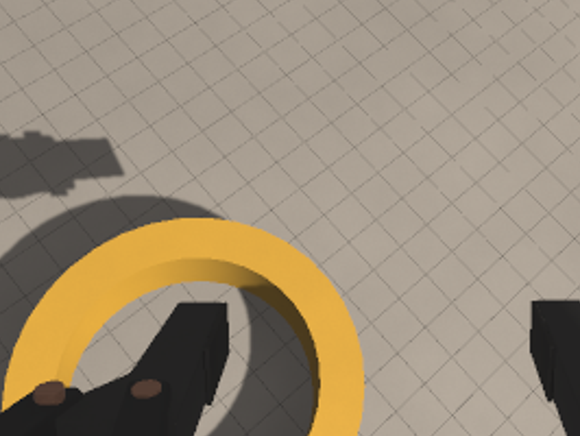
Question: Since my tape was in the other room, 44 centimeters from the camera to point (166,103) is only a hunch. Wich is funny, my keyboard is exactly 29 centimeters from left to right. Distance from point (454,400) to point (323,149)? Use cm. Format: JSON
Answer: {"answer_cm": 10}

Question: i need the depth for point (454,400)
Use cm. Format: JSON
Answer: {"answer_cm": 29}

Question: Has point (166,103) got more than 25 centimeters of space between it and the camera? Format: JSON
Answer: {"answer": true}

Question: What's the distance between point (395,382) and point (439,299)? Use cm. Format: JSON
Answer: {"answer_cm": 3}

